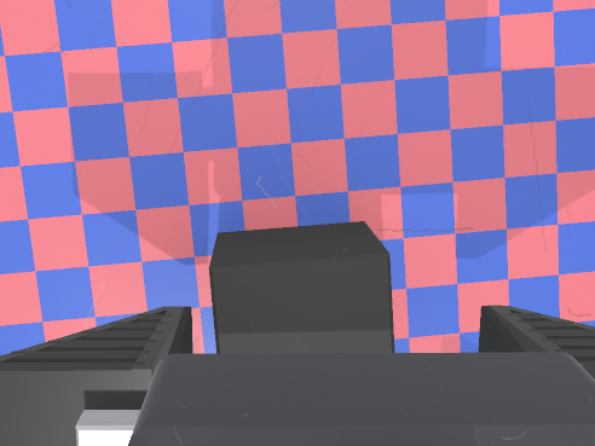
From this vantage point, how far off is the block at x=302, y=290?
approximately 154 mm

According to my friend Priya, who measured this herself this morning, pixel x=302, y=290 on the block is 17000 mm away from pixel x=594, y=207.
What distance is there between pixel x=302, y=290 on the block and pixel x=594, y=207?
That 17000 mm doesn't fit this picture. I'd estimate 89 mm.

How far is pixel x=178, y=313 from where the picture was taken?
approximately 153 mm

